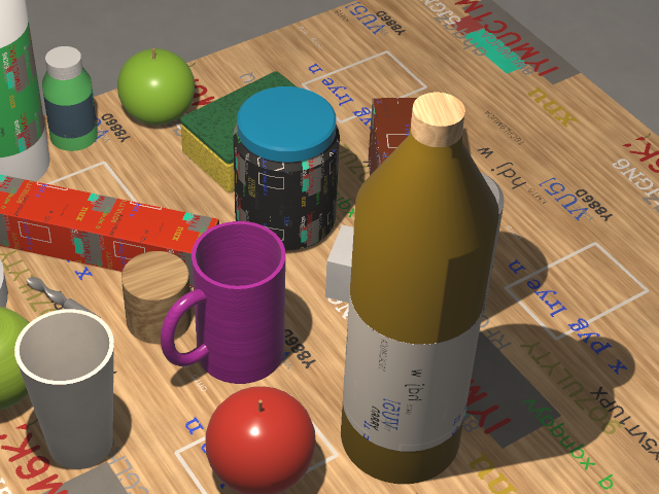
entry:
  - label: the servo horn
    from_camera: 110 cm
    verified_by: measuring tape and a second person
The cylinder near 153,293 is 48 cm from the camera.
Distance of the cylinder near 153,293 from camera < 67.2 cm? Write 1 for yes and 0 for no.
1

